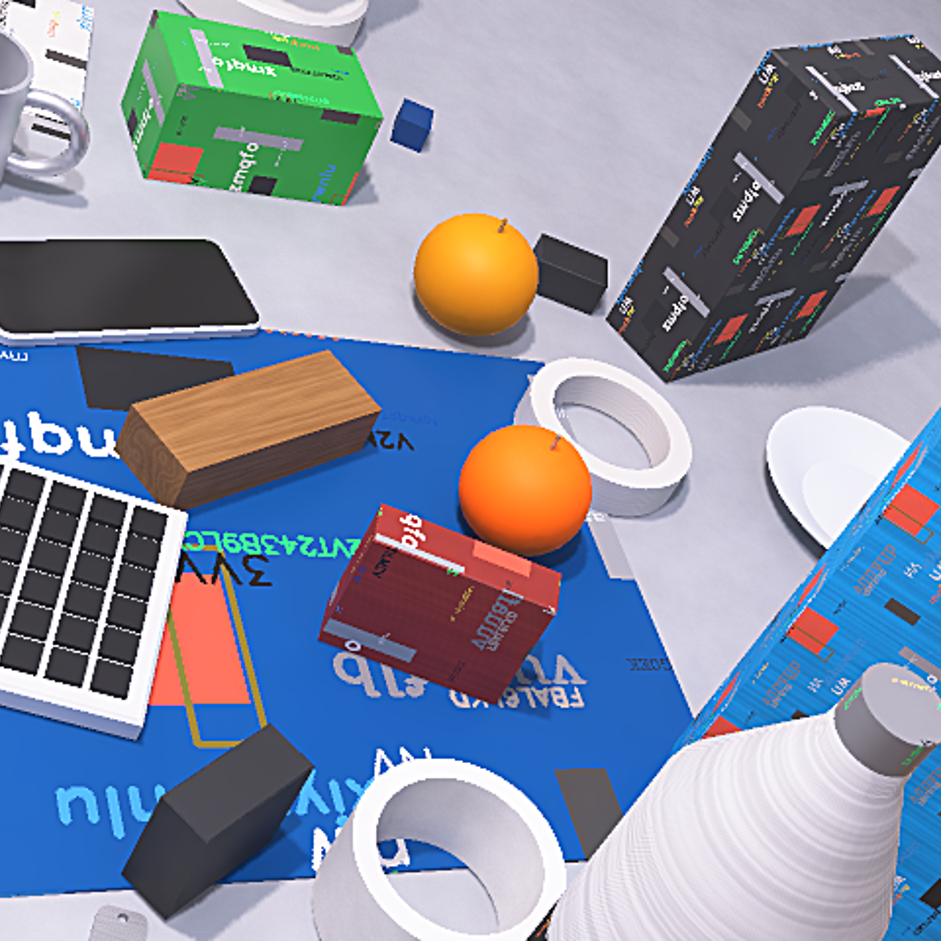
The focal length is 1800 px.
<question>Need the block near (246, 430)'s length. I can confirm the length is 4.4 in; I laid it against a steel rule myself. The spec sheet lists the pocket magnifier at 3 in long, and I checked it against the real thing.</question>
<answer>4.4 in</answer>
